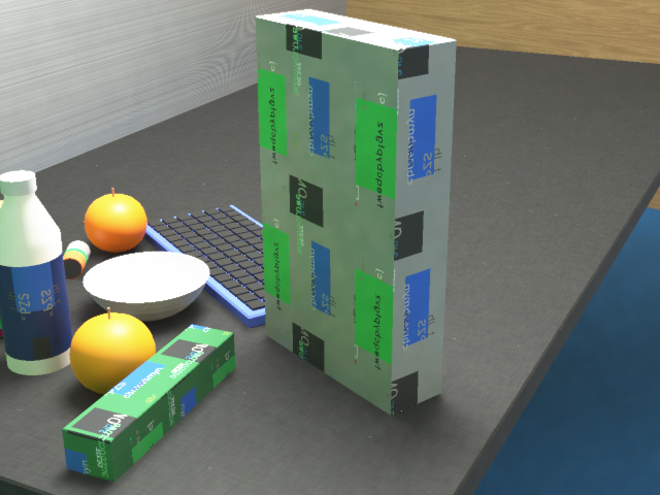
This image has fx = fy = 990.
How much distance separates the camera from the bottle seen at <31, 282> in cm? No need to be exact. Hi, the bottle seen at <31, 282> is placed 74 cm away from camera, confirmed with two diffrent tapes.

74

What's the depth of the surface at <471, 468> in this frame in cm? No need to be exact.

65

